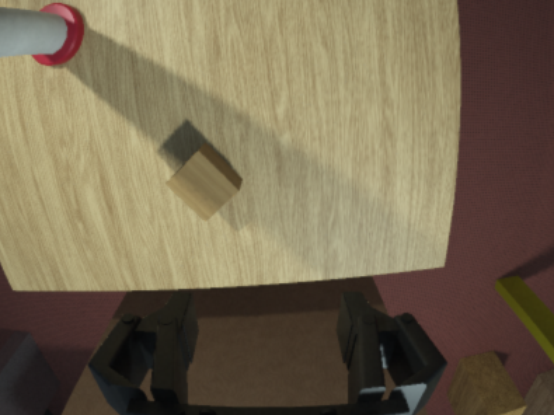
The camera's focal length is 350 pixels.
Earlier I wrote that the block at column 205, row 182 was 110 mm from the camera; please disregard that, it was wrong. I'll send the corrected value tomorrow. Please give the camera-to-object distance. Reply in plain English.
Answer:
Somewhere near 414 mm.
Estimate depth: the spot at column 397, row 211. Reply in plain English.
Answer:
483 mm from the camera.
